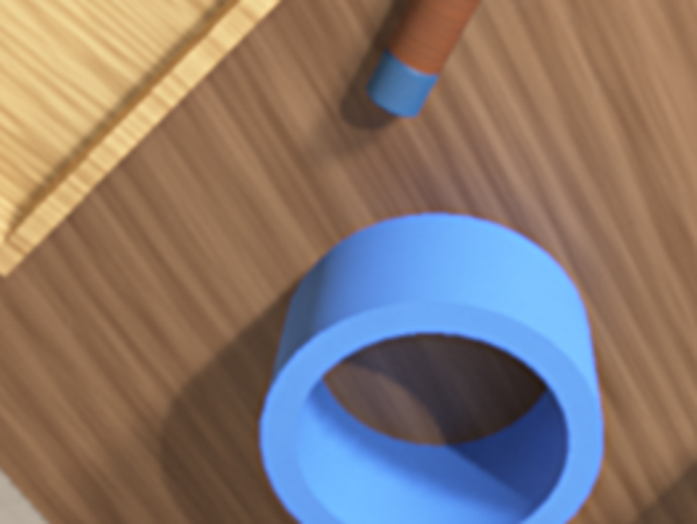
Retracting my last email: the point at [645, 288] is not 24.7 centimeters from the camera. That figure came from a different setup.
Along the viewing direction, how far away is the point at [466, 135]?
35.2 centimeters

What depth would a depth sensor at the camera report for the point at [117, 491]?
42.8 centimeters

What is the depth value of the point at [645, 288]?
37.2 centimeters

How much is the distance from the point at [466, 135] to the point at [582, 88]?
3.5 centimeters

